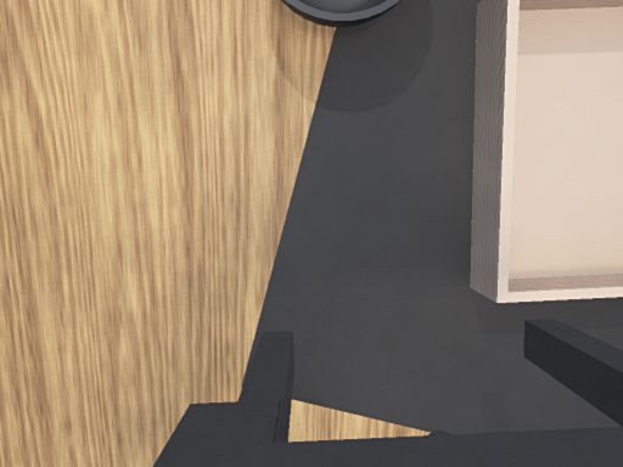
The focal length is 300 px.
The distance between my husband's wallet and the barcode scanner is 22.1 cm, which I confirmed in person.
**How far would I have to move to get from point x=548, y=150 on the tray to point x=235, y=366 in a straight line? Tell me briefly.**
Somewhere around 21.1 cm.

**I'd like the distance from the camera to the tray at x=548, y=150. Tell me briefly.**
I'd say 16 cm.

